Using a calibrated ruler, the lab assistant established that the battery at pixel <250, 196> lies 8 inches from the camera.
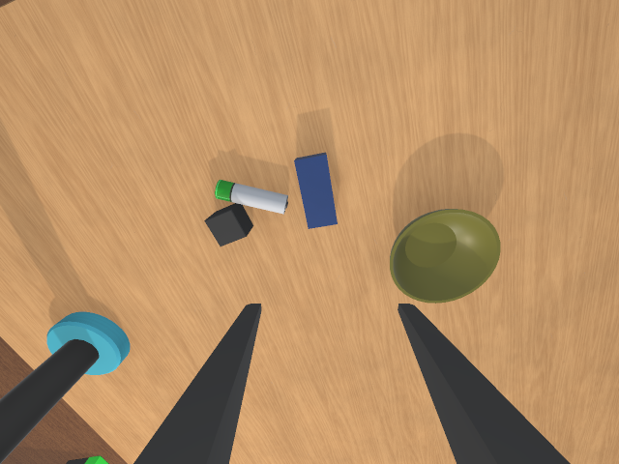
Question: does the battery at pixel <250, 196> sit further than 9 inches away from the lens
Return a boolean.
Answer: false

